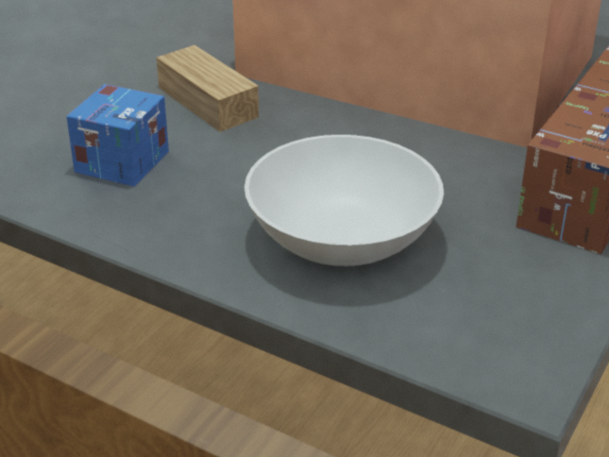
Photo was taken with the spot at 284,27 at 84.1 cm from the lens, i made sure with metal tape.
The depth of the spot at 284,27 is 84.1 cm.
